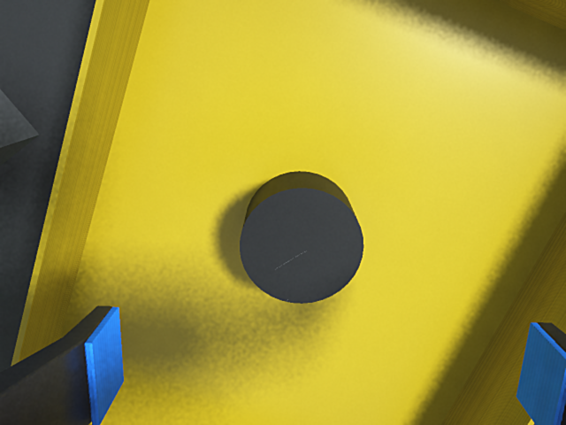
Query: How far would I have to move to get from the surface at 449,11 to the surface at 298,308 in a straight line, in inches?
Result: 5.4 in
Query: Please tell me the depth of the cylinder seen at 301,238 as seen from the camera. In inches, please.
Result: 7.2 in
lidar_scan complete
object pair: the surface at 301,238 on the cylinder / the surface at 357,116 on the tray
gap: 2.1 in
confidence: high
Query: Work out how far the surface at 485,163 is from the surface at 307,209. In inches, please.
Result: 3.1 in
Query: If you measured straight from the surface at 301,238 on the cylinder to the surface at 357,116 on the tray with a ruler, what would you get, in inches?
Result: 2.1 in
